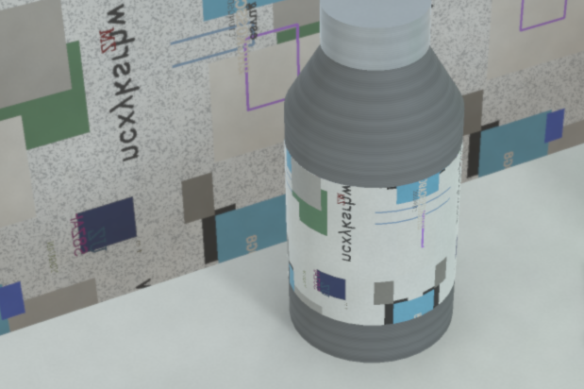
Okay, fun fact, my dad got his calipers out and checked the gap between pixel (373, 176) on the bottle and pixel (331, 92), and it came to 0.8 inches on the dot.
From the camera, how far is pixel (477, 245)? 16 inches.
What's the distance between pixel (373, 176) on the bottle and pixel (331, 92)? 0.8 inches.
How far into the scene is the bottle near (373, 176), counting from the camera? 13.4 inches.
